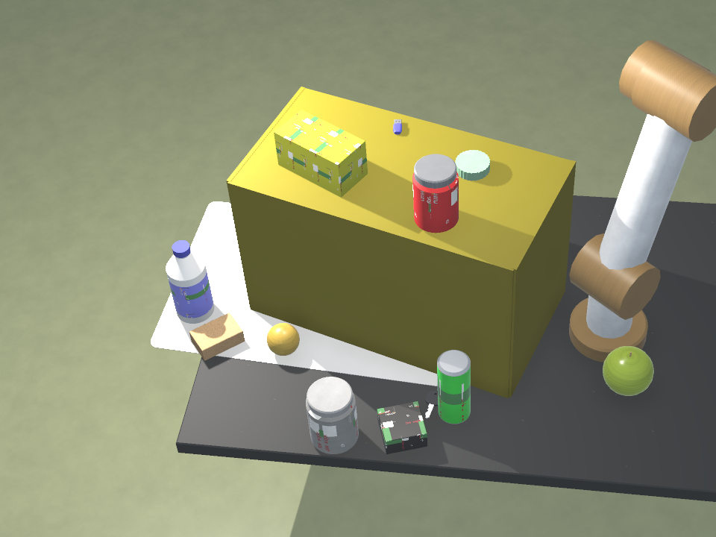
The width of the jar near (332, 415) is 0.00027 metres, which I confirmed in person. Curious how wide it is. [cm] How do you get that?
0.00027 metres can't be right, so I'll go by the picture.
Distance: about 200.8 cm
Endpoints: (308, 417), (356, 413)
Apparent size = sqrt((356 - 308)^2 + (417 - 413)^2) = 48 px
Focal length: about 1280 px
Real size = distance * apparent size / focal length = 200.8 * 48 / 1280 = 7.5 cm
